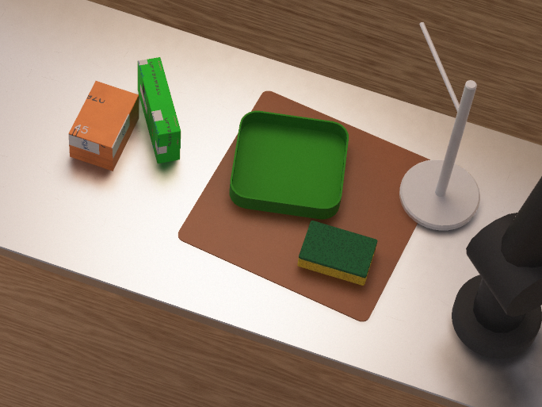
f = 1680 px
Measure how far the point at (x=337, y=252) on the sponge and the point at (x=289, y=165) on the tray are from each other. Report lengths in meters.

0.2 m

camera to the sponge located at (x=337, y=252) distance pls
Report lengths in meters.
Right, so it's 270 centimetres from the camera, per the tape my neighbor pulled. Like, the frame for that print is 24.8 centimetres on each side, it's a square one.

2.7 m

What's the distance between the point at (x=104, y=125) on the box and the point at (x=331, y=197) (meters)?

0.39 m

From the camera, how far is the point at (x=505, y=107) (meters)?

3.26 m

